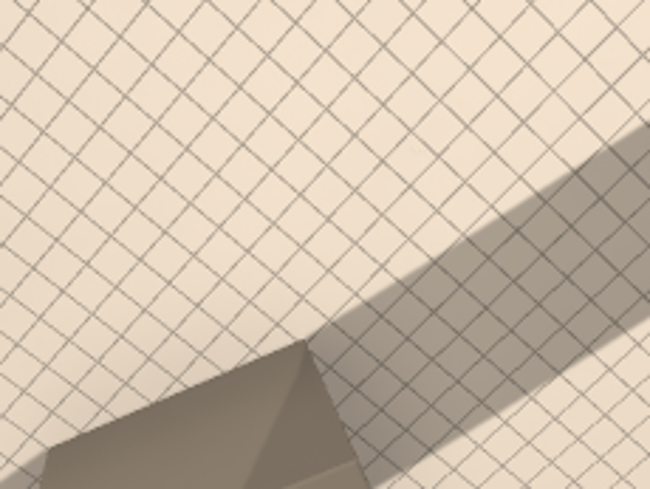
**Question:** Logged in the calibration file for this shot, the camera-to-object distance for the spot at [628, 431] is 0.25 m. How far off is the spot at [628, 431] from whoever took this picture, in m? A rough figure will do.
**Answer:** 0.25 m.

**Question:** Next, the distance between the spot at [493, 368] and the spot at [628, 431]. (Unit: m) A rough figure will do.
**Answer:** 0.04 m.

